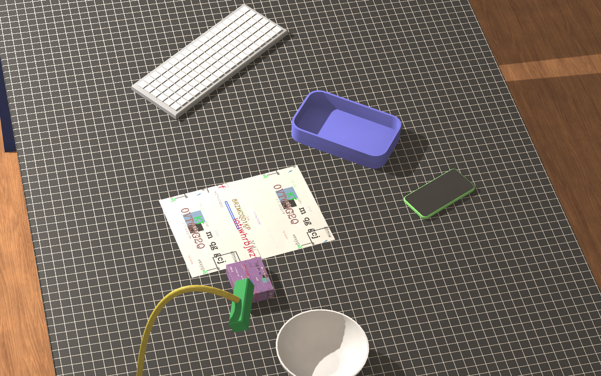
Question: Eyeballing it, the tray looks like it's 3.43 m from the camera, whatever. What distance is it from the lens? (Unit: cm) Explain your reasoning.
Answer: Actual size: about 22.2 cm
Opposite edges: (297, 111), (395, 146)
Size in the image = sqrt((395 - 297)^2 + (146 - 111)^2) = 104 px
Focal length: about 1670 px
Depth = focal length * actual size / size in the image = 1670 * 22.2 / 104 = 356.5 cm
